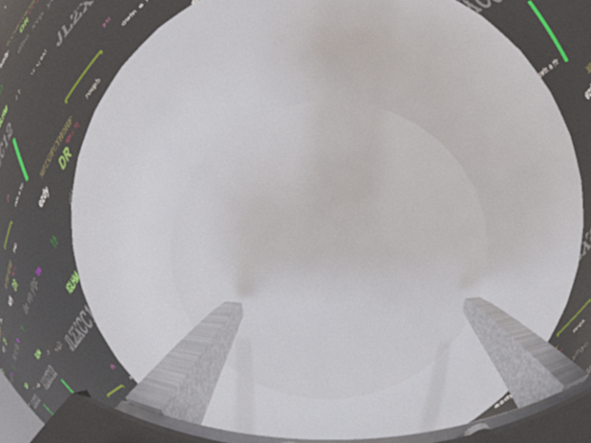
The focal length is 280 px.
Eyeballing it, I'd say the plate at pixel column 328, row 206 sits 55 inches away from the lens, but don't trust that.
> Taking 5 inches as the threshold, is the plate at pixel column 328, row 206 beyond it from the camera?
no
